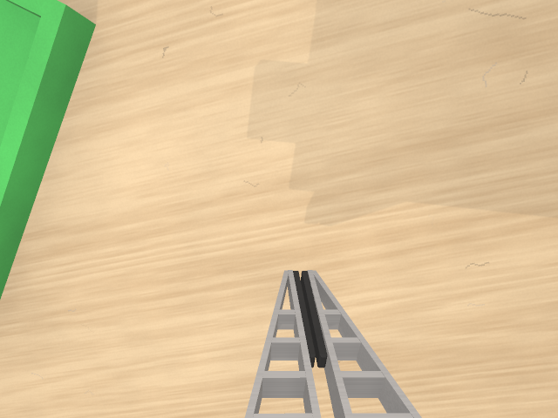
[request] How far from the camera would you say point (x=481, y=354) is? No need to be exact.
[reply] Point (x=481, y=354) is at a depth of 6 in.
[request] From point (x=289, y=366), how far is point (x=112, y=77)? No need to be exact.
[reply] A straight line from point (x=289, y=366) to point (x=112, y=77) would be 6 in long.
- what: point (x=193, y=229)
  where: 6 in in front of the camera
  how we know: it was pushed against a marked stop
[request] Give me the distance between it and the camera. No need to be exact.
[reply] Relative to the camera, point (x=193, y=229) sits at a depth of 6 in.
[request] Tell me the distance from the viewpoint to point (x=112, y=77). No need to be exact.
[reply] The range from the camera to point (x=112, y=77) is 6 in.
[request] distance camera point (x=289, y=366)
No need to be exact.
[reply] The range from the camera to point (x=289, y=366) is 6 in.
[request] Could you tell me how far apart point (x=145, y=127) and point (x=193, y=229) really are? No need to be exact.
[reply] The 3D distance between point (x=145, y=127) and point (x=193, y=229) comes to 2 in.
